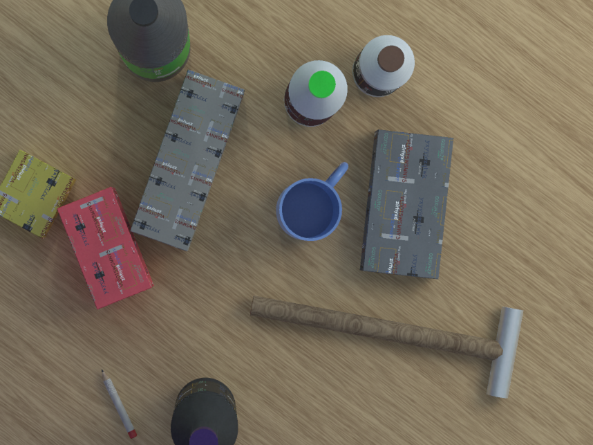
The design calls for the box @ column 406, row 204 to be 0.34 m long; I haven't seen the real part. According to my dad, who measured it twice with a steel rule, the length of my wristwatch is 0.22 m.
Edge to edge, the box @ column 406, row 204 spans 0.1 m.
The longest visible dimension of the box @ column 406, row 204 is 0.17 m.
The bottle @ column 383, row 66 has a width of 0.06 m.
